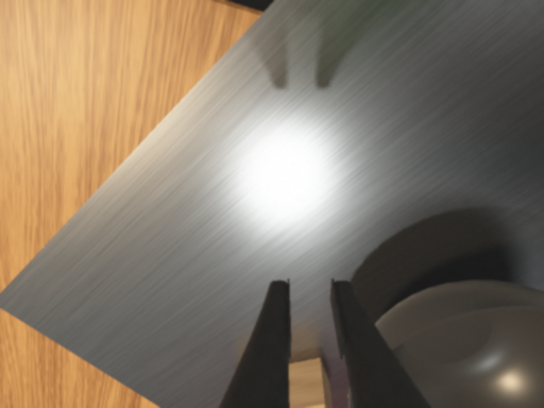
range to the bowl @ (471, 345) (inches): 11.4
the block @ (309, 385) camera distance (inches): 11.3
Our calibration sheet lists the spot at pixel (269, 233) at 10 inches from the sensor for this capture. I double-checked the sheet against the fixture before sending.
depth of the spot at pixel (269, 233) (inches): 10
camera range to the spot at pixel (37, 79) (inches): 8.3
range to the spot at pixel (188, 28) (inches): 7.8
